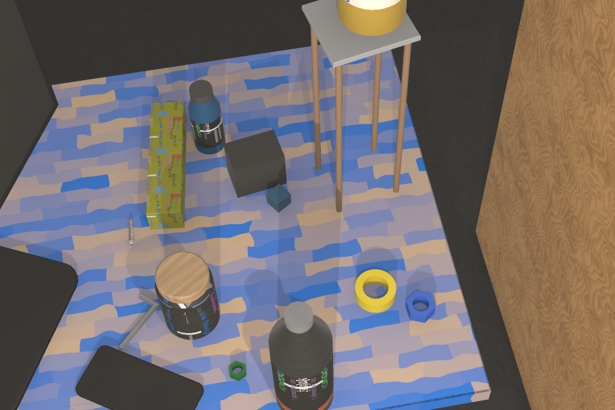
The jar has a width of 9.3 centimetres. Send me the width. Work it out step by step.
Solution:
Real span ≈ 9.3 cm (given)
So the width is 9.3 cm.
